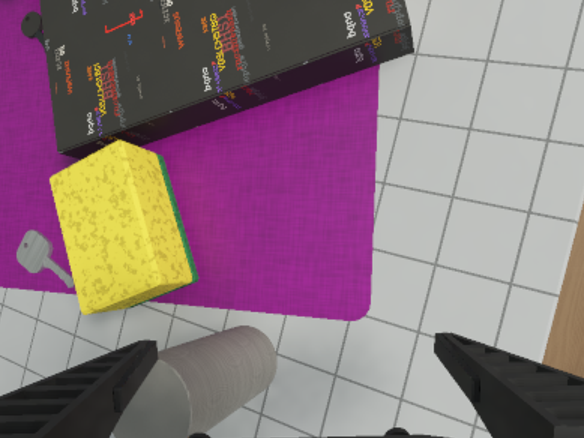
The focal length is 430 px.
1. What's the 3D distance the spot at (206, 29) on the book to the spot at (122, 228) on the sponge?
12cm
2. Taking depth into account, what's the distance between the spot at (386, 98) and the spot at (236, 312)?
14.8cm
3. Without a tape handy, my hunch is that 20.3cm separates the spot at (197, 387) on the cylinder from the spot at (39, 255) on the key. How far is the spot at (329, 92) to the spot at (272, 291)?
11.8cm
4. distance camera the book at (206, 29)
24.1cm
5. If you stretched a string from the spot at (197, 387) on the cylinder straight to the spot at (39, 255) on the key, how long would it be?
19.9cm
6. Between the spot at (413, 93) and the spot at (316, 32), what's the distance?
6cm
